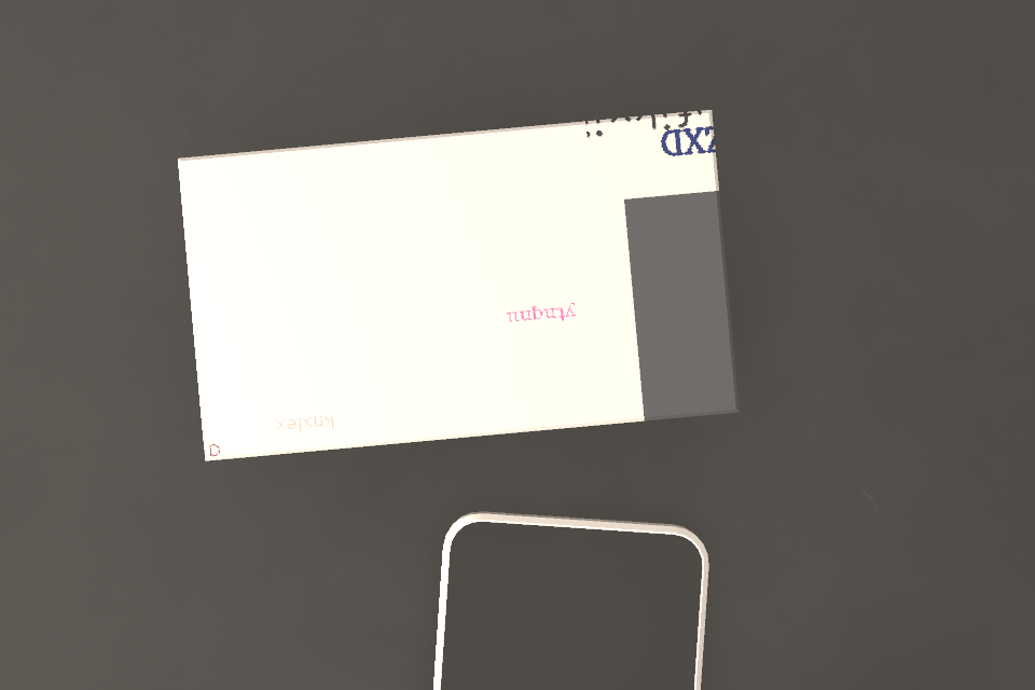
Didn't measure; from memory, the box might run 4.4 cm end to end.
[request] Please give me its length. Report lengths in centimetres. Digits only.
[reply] 11.9
